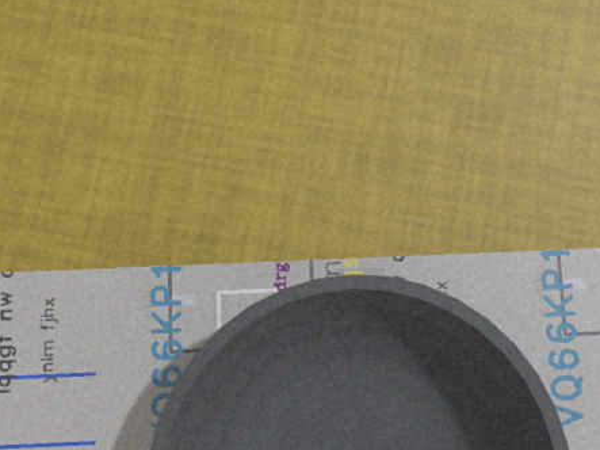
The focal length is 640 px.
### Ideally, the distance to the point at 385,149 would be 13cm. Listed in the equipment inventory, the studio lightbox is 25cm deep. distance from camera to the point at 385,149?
17.1cm

